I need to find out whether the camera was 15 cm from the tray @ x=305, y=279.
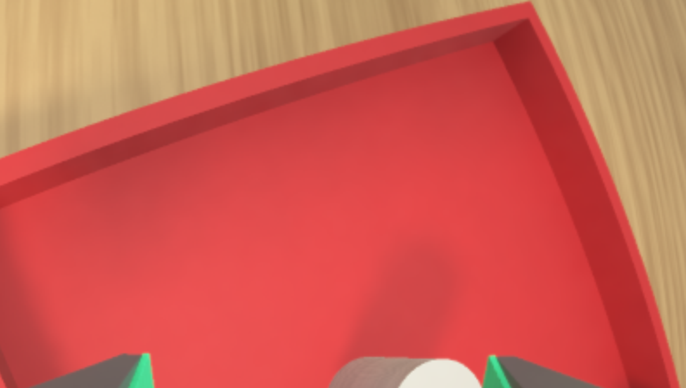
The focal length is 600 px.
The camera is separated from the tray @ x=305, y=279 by 21.3 cm.
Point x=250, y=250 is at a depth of 20.7 cm.
